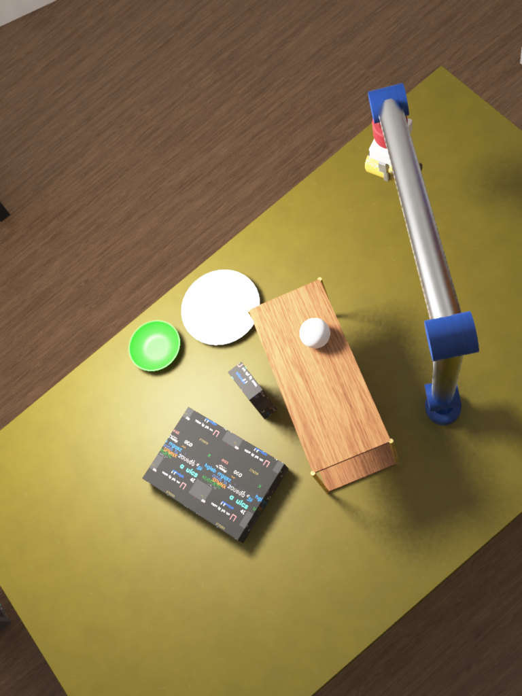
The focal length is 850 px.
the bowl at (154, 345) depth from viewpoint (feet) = 7.3
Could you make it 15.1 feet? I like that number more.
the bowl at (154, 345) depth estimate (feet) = 7.3
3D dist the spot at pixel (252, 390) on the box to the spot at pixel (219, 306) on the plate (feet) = 1.2
